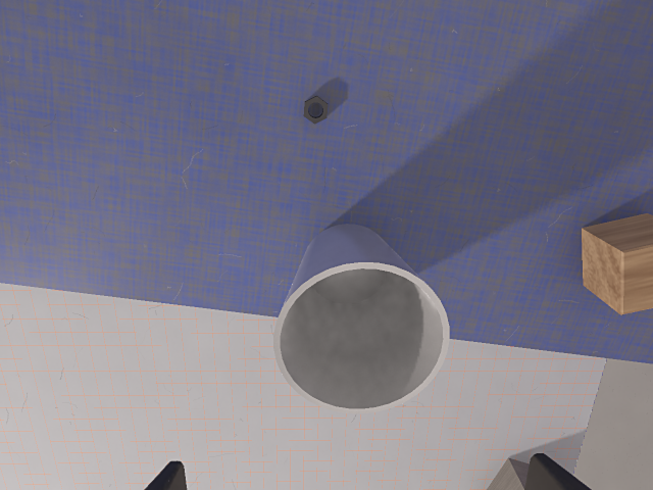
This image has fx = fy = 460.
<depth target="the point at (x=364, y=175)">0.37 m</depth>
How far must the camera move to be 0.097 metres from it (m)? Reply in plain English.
That comes to 0.273 metres.

